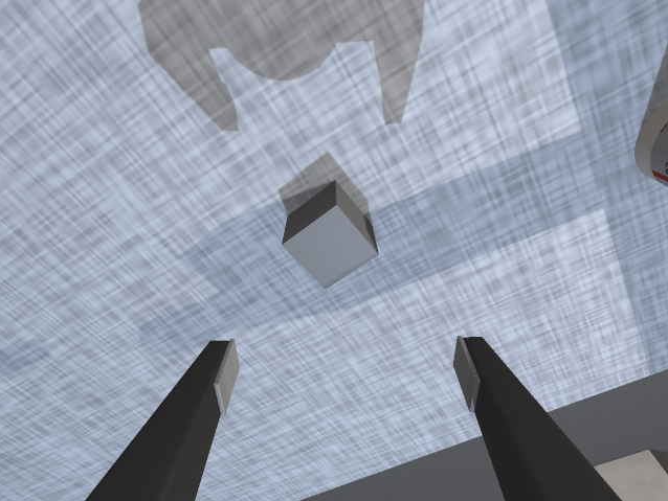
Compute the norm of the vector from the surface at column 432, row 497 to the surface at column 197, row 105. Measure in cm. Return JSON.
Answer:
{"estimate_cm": 184.4}
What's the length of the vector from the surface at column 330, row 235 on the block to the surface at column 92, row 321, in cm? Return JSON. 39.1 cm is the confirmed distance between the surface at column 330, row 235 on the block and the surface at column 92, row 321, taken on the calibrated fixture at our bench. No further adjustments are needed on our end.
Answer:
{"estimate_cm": 39.1}
